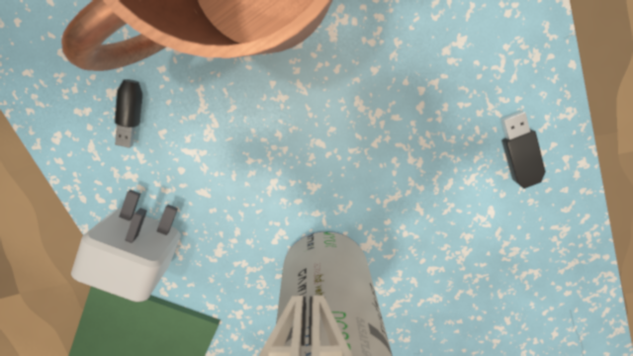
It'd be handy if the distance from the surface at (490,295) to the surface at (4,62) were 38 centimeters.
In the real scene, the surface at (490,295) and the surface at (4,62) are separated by 32 centimeters, point to point.
